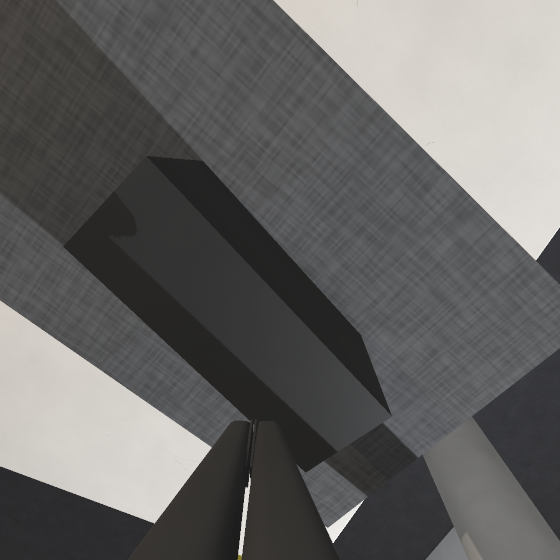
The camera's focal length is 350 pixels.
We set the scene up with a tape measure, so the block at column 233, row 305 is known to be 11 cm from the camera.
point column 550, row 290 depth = 16.6 cm
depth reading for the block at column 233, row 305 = 11 cm
